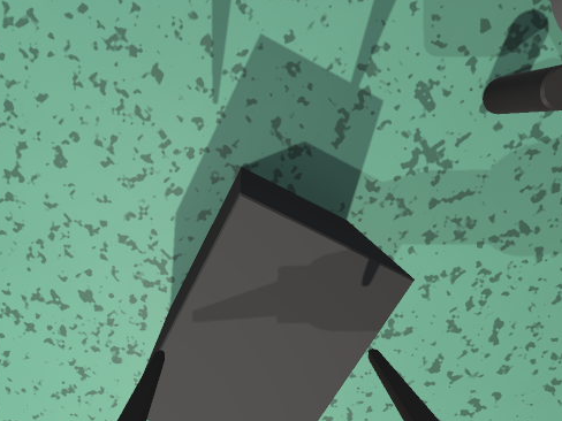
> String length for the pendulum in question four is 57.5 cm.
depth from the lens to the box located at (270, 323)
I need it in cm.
14.5 cm
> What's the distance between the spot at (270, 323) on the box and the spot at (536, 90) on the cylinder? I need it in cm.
17.2 cm
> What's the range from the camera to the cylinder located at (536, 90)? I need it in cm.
19.2 cm
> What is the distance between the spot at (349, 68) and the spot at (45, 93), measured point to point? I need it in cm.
18.6 cm
